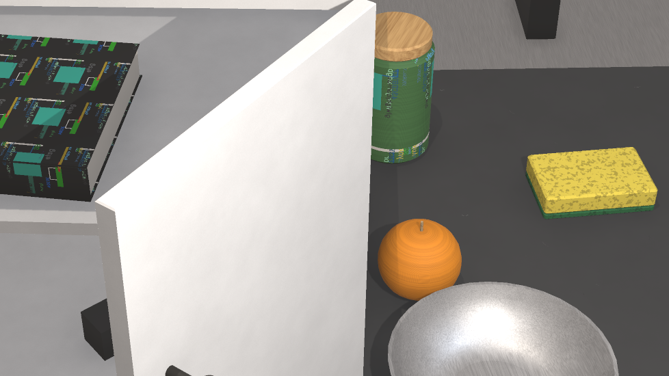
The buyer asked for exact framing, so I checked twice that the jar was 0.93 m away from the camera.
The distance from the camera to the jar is 0.93 m.
